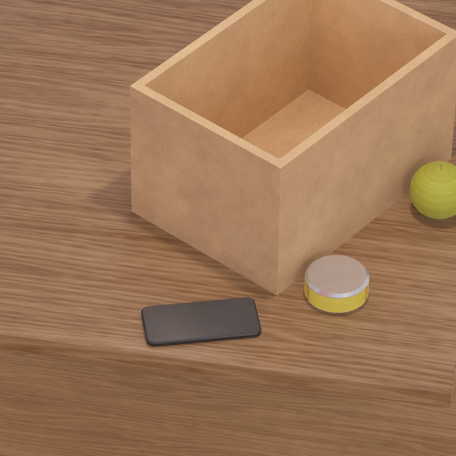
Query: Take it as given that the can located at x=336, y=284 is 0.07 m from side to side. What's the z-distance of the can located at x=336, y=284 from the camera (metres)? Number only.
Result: 3.22
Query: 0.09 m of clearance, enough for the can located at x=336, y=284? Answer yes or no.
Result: yes
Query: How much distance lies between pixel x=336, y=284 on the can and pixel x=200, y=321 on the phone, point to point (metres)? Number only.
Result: 0.16
